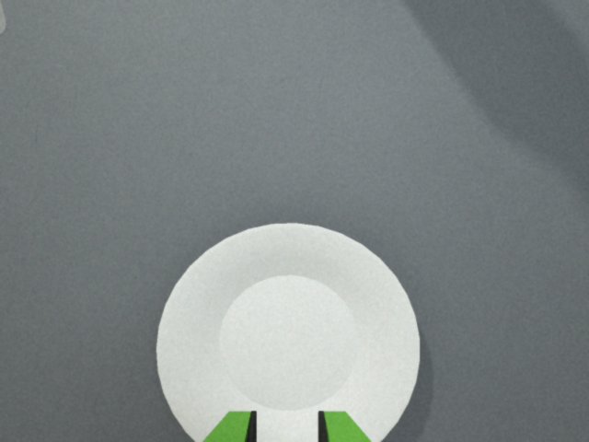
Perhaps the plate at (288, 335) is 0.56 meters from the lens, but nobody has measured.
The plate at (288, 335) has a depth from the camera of 0.28 meters.
